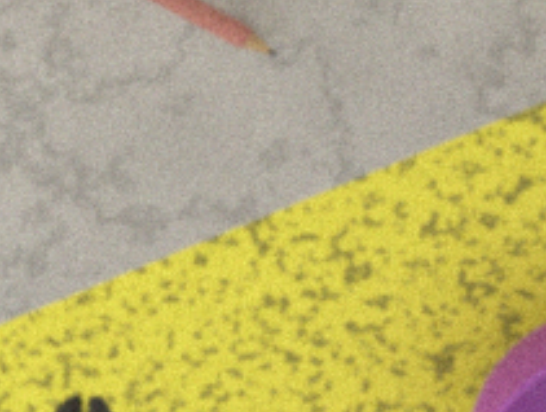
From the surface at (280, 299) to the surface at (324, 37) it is 132 millimeters.
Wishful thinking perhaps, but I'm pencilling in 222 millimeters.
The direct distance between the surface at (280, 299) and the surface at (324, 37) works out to 132 millimeters.
